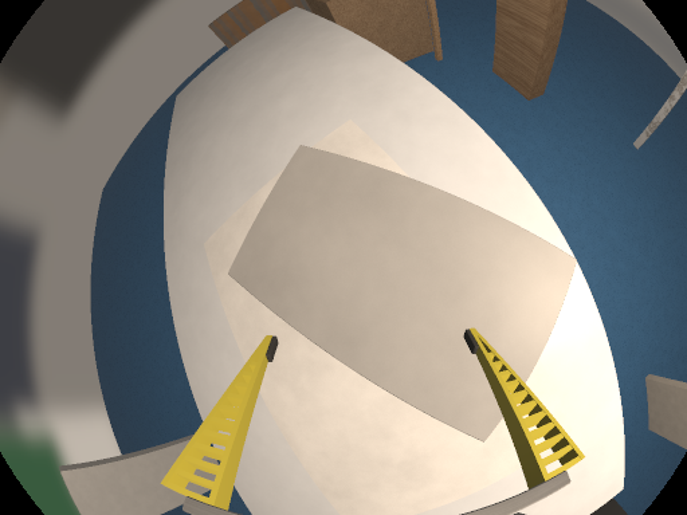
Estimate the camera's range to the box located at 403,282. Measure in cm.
15.8
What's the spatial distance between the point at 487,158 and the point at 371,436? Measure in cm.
30.8
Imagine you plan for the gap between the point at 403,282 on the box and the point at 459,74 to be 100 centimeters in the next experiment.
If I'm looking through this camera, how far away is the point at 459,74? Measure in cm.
108.6
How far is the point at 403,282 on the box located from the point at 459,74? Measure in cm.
160.9
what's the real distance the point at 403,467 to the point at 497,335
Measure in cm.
17.1
